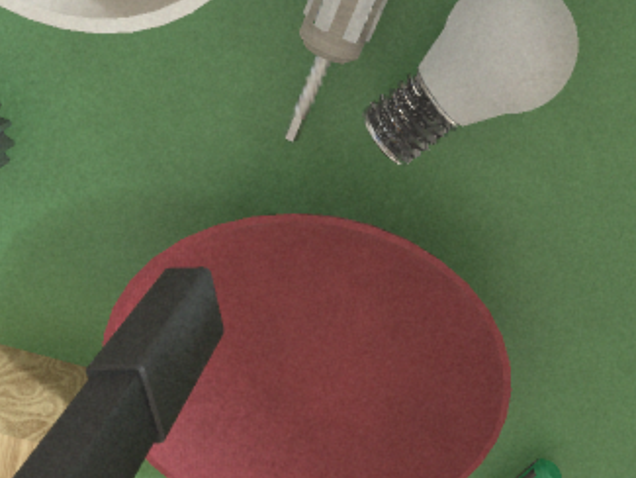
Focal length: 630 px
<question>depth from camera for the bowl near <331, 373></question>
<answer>Somewhere near 0.308 m.</answer>
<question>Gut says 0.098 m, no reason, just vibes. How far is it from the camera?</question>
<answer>0.308 m, roughly.</answer>
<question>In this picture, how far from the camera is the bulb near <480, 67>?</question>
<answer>It's 0.183 m away.</answer>
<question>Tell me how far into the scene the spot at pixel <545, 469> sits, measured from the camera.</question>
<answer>The camera is 0.308 m from the spot at pixel <545, 469>.</answer>
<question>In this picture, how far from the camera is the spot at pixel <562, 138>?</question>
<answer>The camera is 0.232 m from the spot at pixel <562, 138>.</answer>
